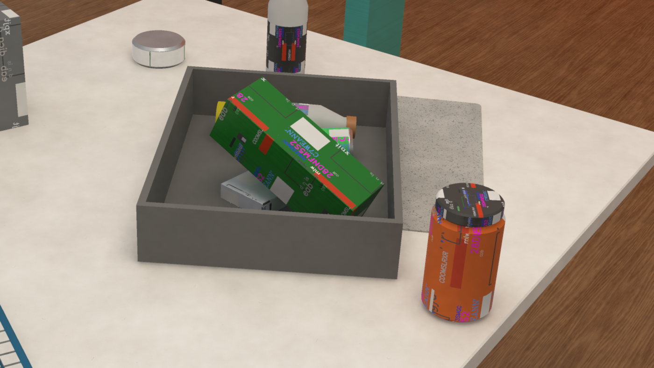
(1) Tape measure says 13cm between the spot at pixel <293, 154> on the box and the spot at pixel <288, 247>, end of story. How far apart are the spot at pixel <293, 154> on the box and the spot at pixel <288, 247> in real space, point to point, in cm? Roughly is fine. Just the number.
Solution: 13
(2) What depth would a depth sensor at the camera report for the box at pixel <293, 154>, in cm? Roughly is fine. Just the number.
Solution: 150
